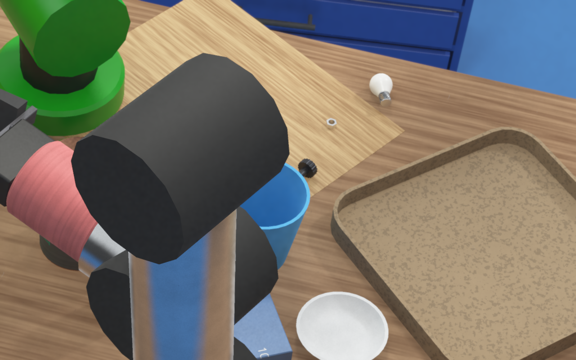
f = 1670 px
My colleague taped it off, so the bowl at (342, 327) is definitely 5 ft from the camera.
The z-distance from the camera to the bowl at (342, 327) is 5 ft.
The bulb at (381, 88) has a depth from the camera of 5.6 ft.
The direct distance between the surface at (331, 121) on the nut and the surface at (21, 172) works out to 1.7 ft.
